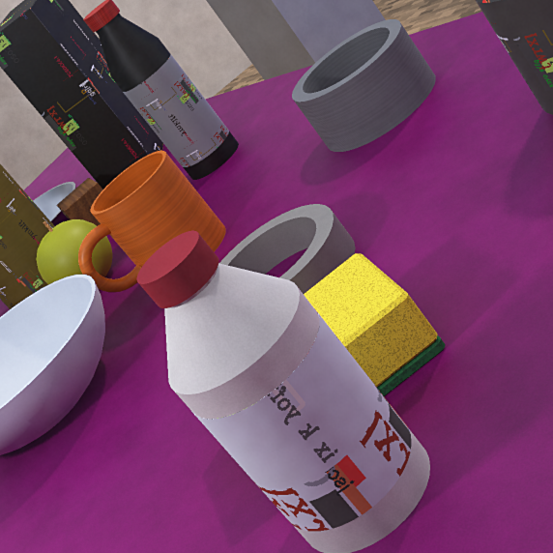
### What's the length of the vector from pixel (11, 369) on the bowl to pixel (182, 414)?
237 mm

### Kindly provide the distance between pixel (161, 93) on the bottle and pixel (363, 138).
222 mm

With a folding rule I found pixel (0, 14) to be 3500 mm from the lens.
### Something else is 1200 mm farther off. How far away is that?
4700 mm

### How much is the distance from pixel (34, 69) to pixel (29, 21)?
45 mm

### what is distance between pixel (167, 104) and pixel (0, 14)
2827 mm

